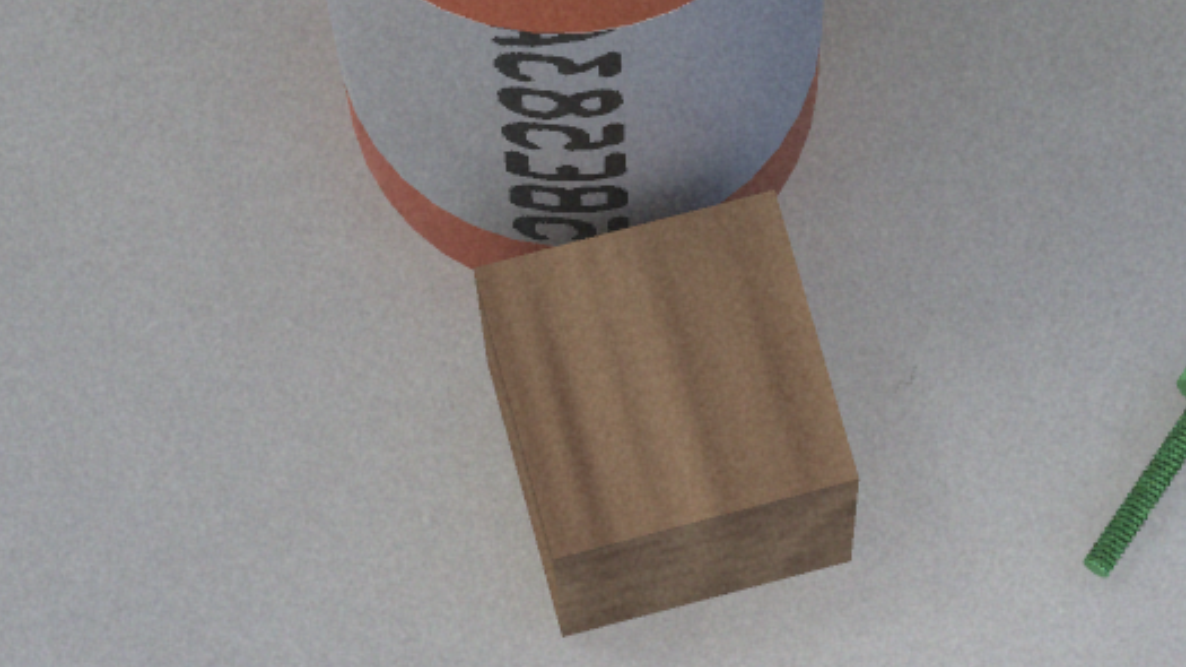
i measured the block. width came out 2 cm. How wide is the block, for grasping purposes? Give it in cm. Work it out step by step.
Real size: about 2.0 cm (given)
So the width is 2.0 cm.
